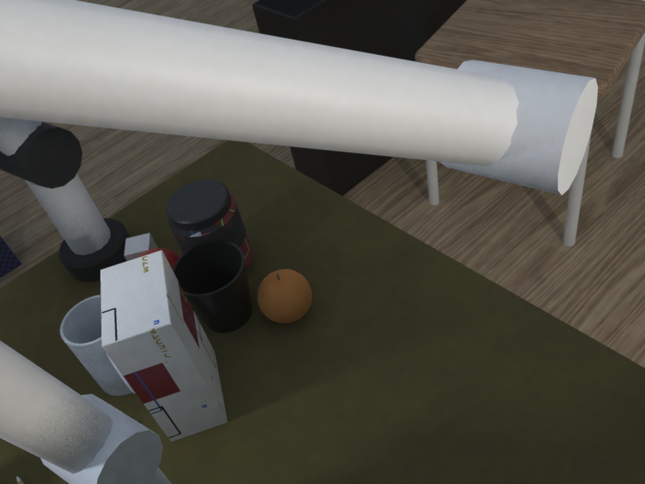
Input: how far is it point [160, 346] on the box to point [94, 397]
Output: 94 mm
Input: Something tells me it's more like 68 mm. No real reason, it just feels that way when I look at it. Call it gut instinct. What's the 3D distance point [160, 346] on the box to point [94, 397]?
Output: Roughly 94 mm.
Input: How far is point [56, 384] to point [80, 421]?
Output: Estimated: 30 mm.
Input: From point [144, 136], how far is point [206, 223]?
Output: That's roughly 1709 mm.
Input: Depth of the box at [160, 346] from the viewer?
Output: Depth: 542 mm.
